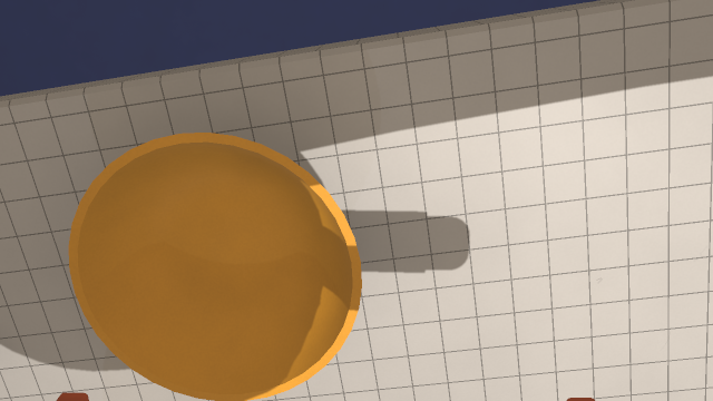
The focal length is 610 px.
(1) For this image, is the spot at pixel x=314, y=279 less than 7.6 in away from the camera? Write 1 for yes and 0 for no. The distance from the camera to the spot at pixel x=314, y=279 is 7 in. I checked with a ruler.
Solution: 1.
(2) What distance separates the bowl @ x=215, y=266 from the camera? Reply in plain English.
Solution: The z-distance from the camera to the bowl @ x=215, y=266 is 7.2 in.
